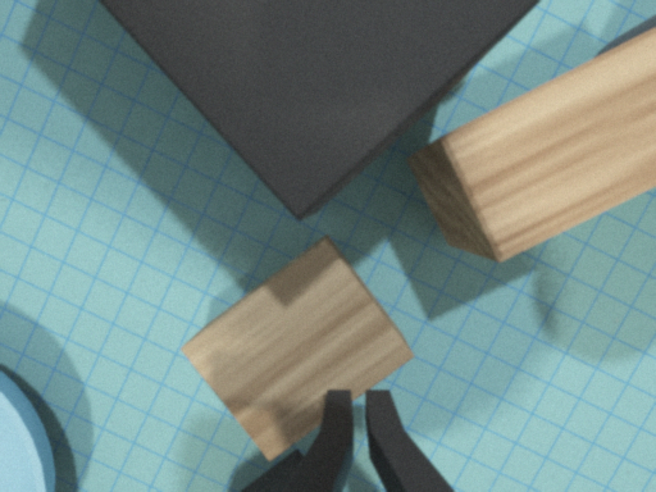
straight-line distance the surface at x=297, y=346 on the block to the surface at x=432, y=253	6.4 centimeters
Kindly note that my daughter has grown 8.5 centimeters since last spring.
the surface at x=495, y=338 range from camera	17.9 centimeters
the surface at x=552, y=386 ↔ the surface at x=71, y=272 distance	19.4 centimeters
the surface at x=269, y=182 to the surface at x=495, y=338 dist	12.8 centimeters
